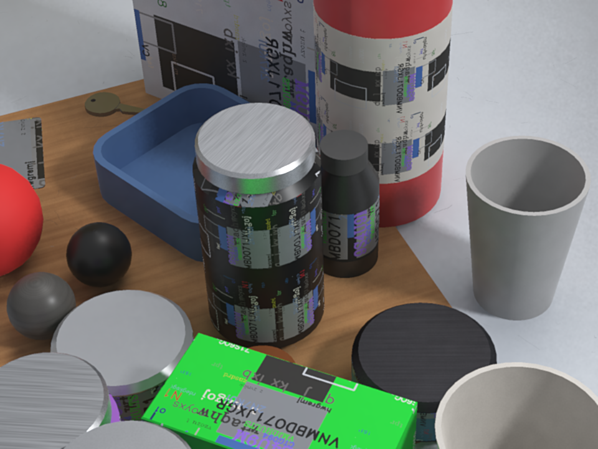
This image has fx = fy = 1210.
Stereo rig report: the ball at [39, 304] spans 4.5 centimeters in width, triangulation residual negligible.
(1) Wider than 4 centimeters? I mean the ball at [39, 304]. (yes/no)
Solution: yes
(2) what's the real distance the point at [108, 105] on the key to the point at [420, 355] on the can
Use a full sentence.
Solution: The direct distance between the point at [108, 105] on the key and the point at [420, 355] on the can works out to 44.1 centimeters.
